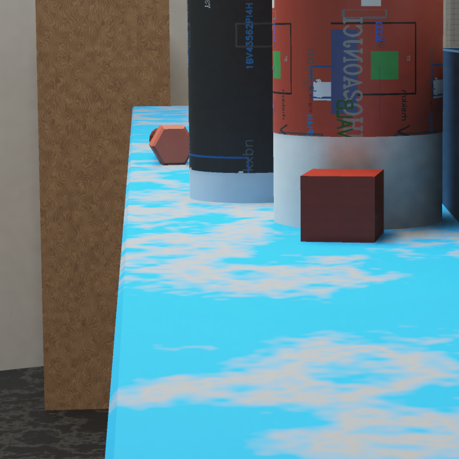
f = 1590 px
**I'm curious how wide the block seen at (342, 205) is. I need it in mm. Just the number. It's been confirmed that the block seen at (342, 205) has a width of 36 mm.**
36

